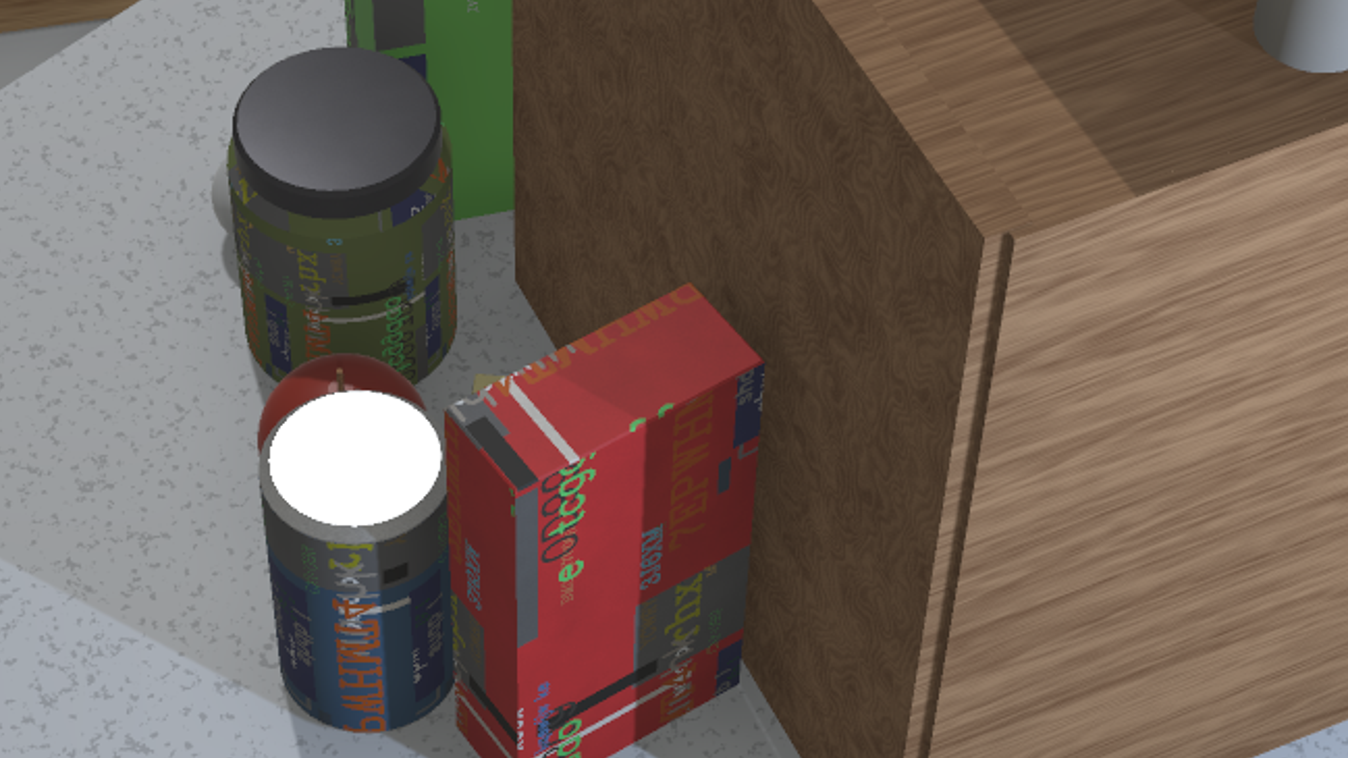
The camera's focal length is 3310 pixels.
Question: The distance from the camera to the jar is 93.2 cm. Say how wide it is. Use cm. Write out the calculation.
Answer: Distance from the camera = 93.2 cm (as stated)
Endpoints: (233, 221), (451, 214)
Apparent size = sqrt((451 - 233)^2 + (221 - 214)^2) = 218 px
Actual size = distance from the camera * apparent size / focal length = 93.2 * 218 / 3310 = 6.1 cm
